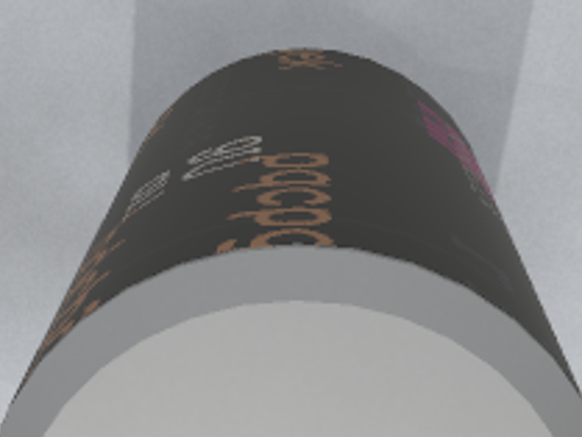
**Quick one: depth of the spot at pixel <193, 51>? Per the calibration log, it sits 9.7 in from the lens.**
9.7 in

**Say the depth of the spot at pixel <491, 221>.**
7 in

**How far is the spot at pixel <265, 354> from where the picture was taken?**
5.2 in

